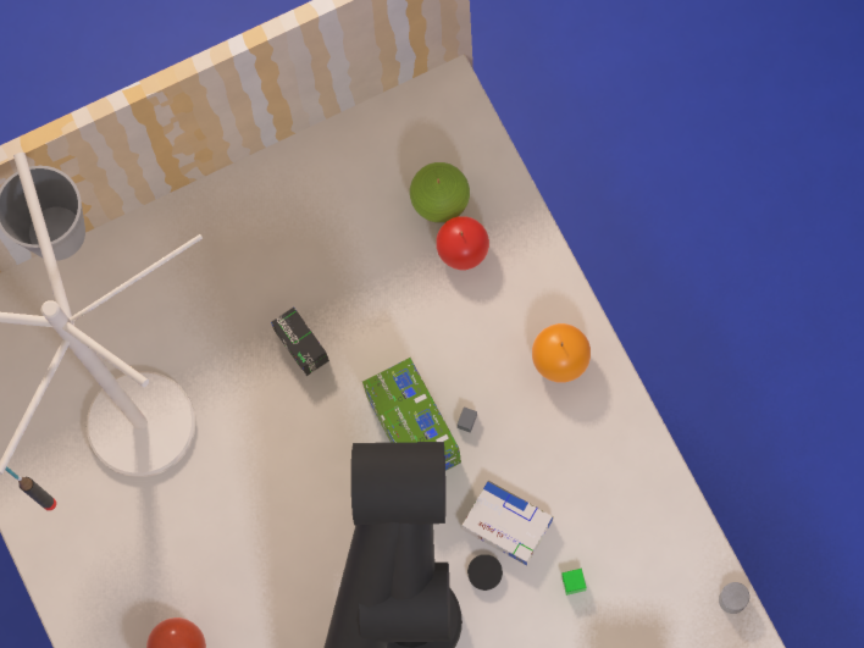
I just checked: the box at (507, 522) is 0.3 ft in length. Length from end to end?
0.3 ft
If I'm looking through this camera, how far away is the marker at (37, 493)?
6.8 ft
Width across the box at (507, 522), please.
0.2 ft
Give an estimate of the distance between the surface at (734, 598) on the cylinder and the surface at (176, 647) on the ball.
2.2 ft
